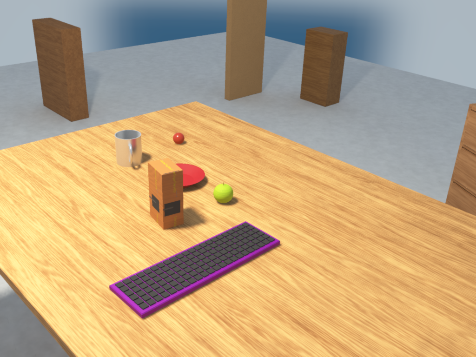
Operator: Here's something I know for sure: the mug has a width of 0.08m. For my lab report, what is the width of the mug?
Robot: 0.08m.
